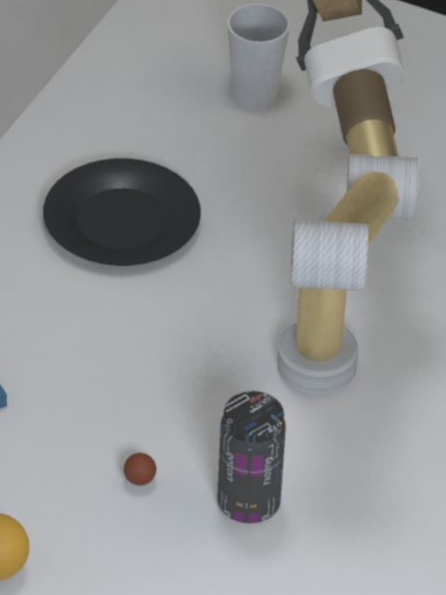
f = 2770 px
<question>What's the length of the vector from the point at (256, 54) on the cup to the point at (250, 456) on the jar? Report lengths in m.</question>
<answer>0.62 meters.</answer>
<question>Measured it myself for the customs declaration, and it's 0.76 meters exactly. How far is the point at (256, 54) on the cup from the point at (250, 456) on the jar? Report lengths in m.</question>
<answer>0.76 meters.</answer>
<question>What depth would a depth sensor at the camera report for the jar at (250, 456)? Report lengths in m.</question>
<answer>3.29 meters.</answer>
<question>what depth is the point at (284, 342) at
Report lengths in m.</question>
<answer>3.55 meters.</answer>
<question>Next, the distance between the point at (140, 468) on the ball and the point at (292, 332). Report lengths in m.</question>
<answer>0.3 meters.</answer>
